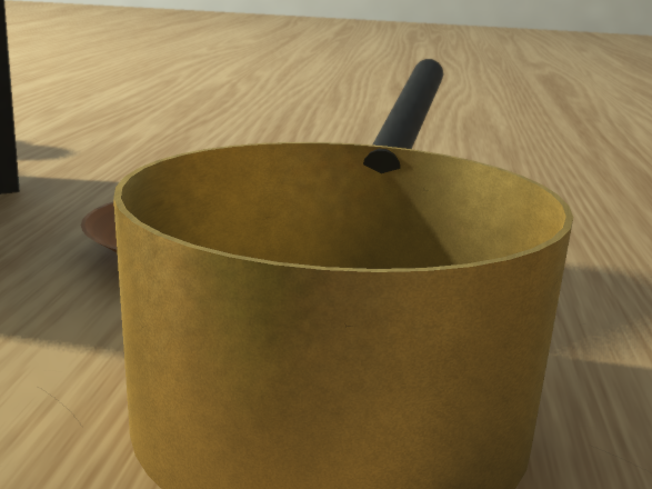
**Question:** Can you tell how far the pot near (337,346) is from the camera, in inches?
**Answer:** 11.5 in

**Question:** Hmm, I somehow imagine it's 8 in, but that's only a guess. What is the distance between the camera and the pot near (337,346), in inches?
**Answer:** 11.5 in

